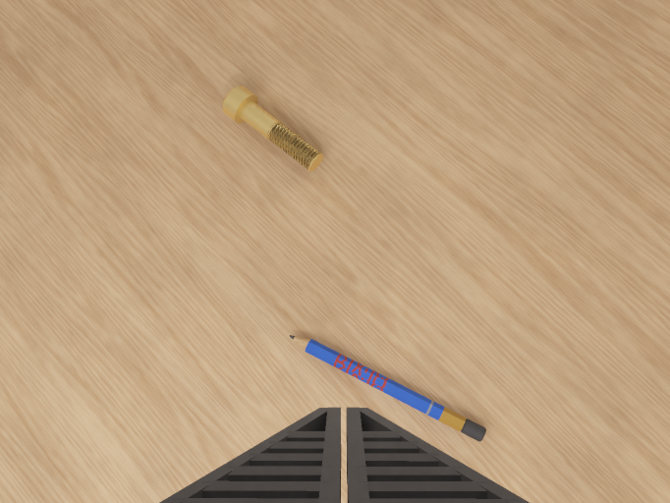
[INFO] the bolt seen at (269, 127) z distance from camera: 44.2 centimetres
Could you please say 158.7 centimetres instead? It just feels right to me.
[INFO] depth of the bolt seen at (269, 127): 44.2 centimetres
